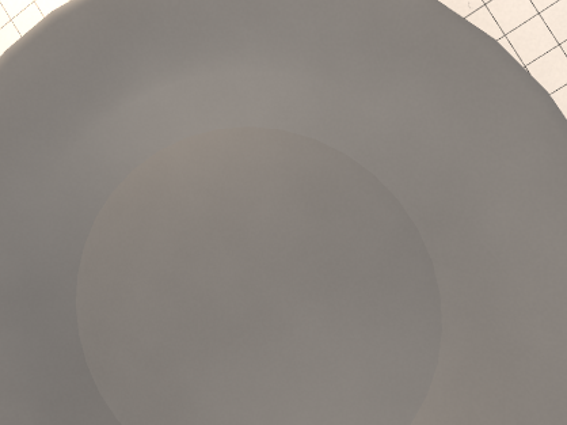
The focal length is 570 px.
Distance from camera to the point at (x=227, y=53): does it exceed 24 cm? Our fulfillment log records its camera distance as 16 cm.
nope
